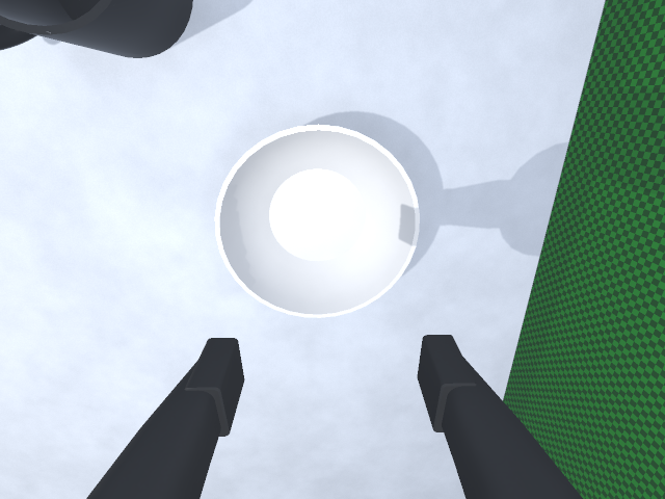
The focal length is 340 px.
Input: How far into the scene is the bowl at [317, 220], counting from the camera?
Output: Estimated at 247 millimetres.
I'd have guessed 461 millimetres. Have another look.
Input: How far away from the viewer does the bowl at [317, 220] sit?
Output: About 247 millimetres.
